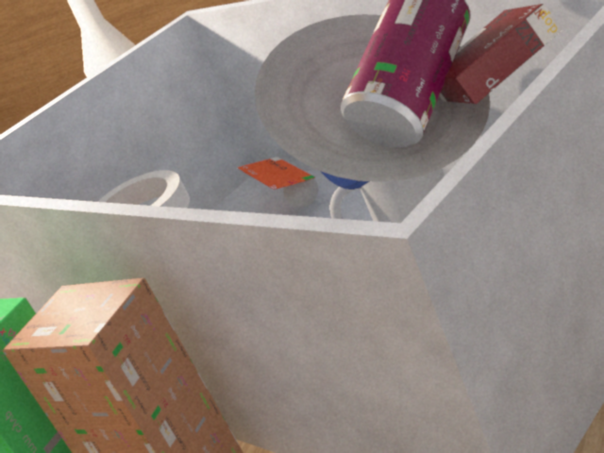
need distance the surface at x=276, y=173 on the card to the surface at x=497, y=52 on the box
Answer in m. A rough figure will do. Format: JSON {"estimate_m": 0.39}
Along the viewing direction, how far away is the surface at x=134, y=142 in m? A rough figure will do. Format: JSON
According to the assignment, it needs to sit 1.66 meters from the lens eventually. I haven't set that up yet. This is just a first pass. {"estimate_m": 1.03}
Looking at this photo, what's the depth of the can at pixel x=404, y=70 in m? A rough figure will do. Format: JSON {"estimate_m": 0.66}
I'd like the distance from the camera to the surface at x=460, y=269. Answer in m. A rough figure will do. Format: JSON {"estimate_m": 0.48}
